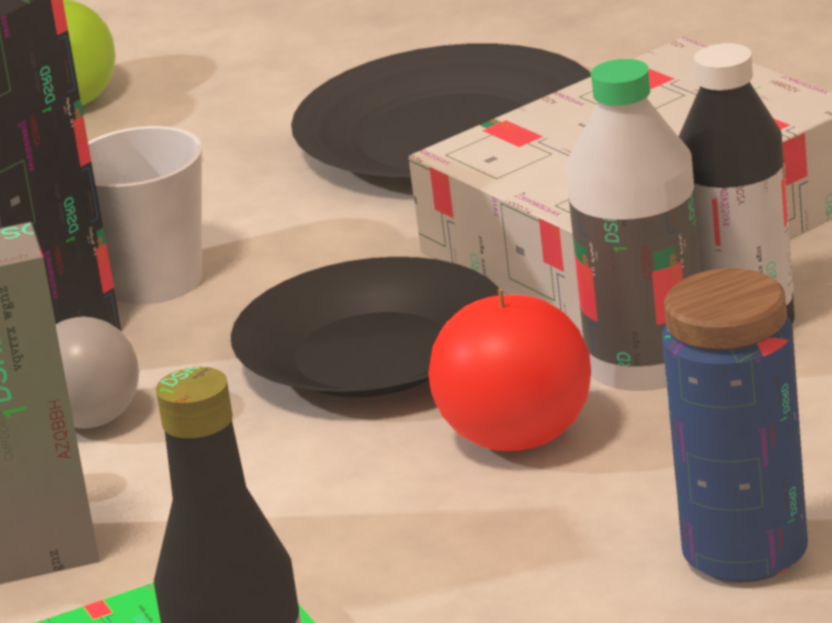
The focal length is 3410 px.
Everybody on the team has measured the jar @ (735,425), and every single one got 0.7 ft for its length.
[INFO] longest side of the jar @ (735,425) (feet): 0.7
